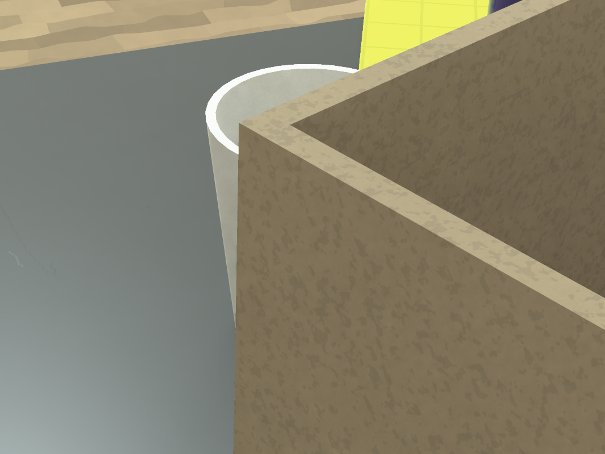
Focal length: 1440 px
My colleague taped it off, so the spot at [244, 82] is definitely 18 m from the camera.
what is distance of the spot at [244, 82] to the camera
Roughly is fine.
That 18 m doesn't fit this picture. I'd estimate 18 in.
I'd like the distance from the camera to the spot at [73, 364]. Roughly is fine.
Around 18 in
